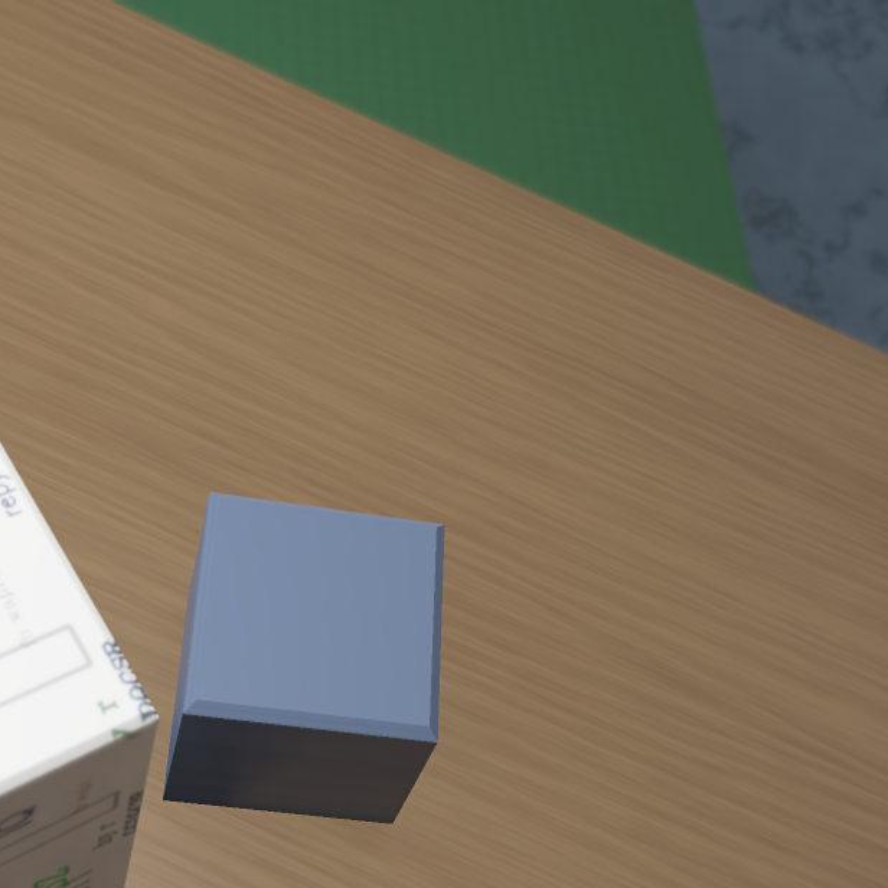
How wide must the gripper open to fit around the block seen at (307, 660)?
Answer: about 31 mm
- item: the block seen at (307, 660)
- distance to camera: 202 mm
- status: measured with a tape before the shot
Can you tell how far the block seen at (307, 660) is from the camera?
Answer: 202 mm
